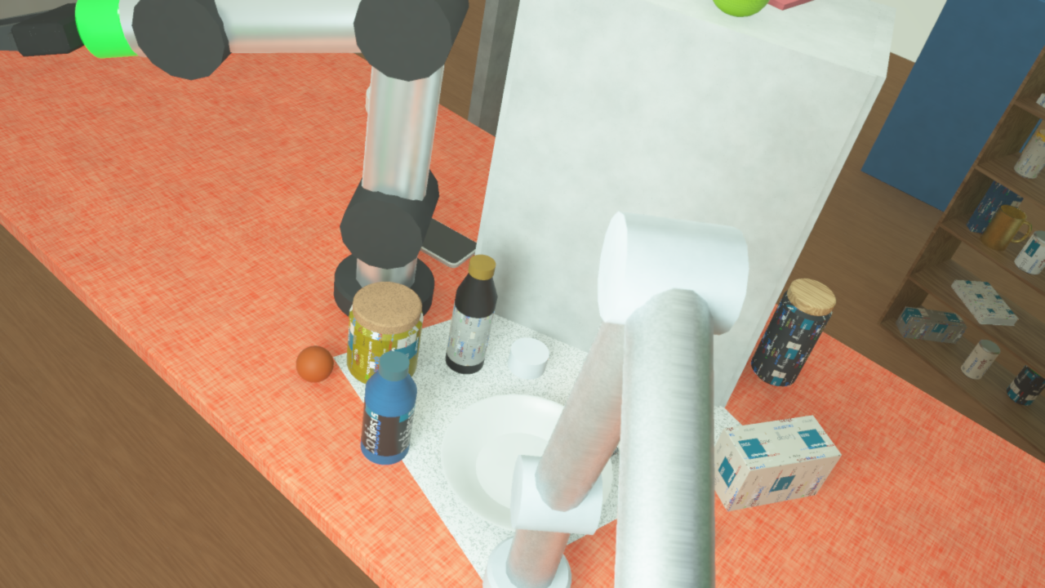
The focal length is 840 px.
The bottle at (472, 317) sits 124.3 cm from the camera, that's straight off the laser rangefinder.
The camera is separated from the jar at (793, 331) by 134.7 cm.
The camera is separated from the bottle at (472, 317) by 124.3 cm.
